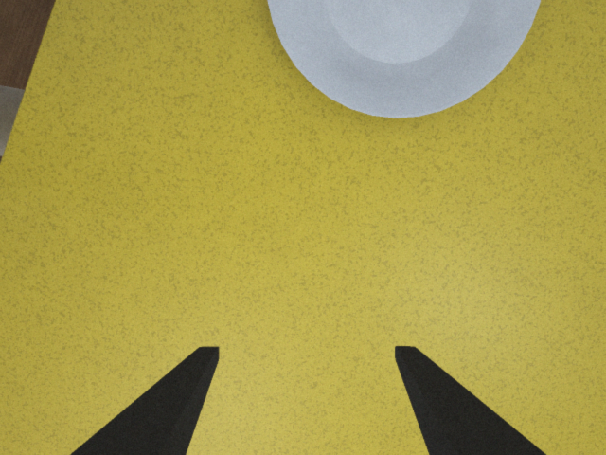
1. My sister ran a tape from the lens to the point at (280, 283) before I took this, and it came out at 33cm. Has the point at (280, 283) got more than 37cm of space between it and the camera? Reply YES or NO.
NO
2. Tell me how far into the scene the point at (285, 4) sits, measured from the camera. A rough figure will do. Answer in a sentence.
The depth of the point at (285, 4) is 28cm.
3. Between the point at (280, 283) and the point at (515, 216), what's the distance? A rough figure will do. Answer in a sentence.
The point at (280, 283) and the point at (515, 216) are 19cm apart.
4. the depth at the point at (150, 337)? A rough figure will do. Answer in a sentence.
Along the camera's viewing axis, the point at (150, 337) is 34cm out.
